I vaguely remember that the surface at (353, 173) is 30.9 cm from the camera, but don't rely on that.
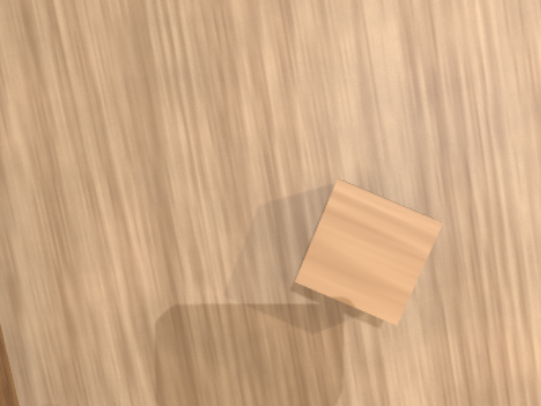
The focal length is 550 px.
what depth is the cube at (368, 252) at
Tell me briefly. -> It's 23.5 cm away.
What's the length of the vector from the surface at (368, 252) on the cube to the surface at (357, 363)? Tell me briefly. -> approx 8.3 cm
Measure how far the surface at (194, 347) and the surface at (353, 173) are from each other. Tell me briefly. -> About 12.9 cm apart.
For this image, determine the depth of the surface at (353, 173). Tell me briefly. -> Looks like 28.4 cm.
